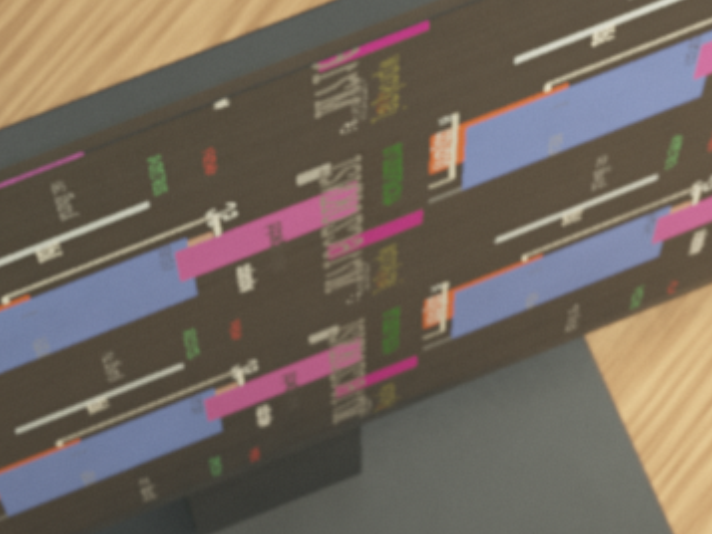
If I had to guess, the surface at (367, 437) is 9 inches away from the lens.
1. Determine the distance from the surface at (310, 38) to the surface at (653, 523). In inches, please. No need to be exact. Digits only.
17
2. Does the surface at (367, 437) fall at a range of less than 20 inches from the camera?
Nope.
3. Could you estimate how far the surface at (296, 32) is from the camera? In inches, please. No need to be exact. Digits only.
26
